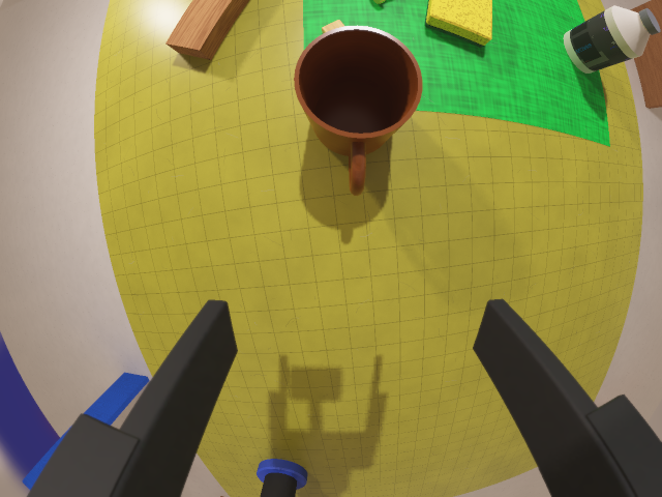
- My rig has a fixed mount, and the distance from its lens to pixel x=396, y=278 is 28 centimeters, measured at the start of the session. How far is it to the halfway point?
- Going by the figure you gave, it's 14 centimeters.
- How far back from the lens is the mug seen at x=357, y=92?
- 23.5 centimeters.
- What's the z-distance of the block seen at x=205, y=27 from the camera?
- The depth is 19.8 centimeters.
